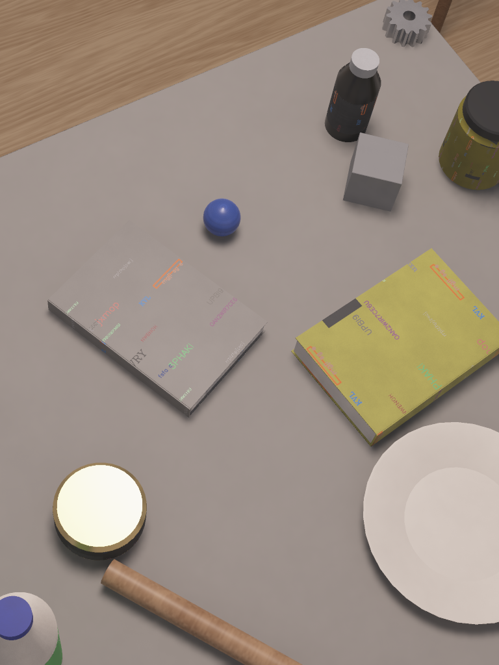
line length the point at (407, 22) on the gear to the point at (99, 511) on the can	69.7 cm.
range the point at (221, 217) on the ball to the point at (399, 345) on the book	22.7 cm.
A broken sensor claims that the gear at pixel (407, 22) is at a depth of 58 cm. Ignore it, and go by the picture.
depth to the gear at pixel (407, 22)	134.2 cm.
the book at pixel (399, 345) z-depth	113.8 cm.
